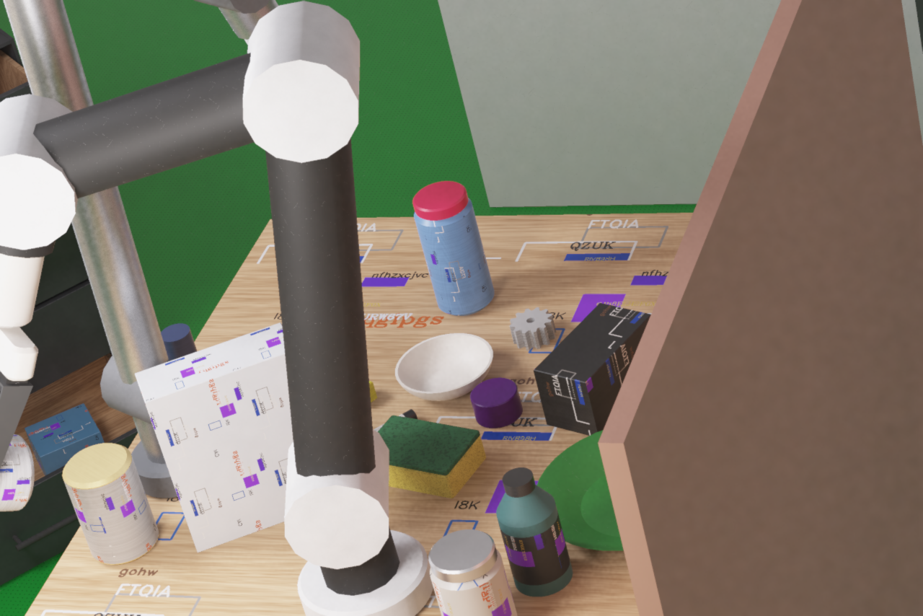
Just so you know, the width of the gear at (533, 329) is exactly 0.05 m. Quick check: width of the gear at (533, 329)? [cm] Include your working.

Actual span ≈ 5.0 cm (given)
Answer: 5.0 cm
